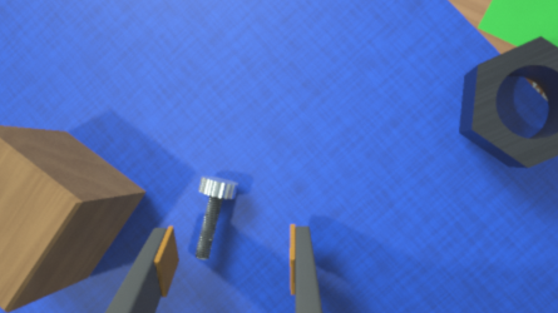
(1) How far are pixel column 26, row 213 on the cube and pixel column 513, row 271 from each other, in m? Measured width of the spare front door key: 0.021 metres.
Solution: 0.171 metres.
